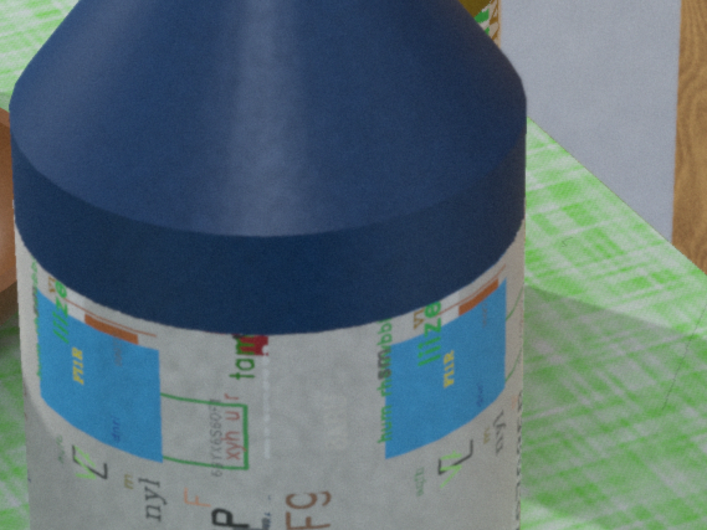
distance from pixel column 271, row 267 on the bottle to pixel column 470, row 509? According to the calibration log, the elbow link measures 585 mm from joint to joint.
Close to 54 mm.
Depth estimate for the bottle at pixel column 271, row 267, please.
Roughly 538 mm from the viewpoint.
